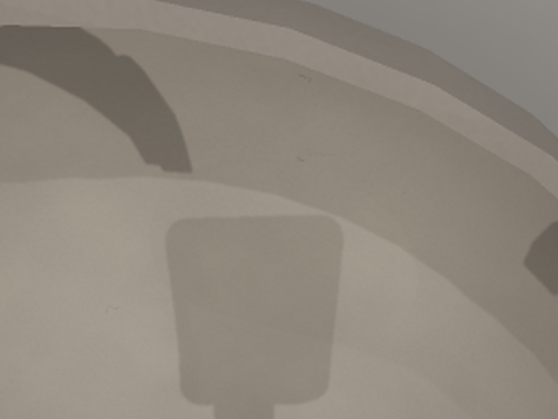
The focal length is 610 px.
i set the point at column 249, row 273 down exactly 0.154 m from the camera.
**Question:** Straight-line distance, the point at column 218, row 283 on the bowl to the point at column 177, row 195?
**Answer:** roughly 0.028 m

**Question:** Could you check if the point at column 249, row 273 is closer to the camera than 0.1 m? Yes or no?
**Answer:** no

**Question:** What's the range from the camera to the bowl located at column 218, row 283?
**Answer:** roughly 0.159 m

